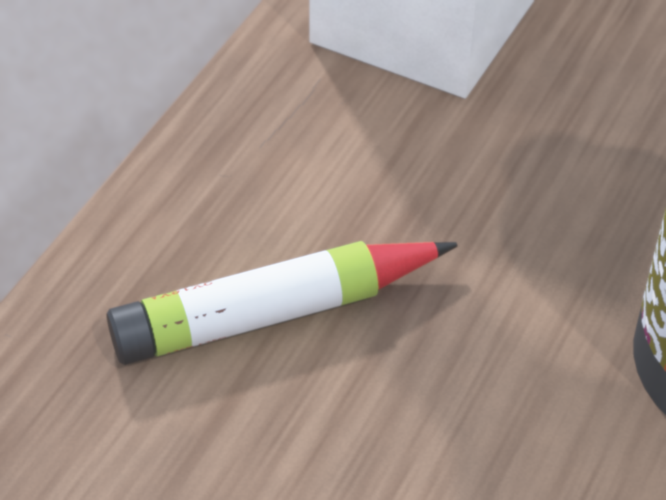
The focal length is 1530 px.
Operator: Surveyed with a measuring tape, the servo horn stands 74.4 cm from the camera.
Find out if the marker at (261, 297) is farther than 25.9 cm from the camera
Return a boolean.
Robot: True
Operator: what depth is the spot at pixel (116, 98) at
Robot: 120.5 cm
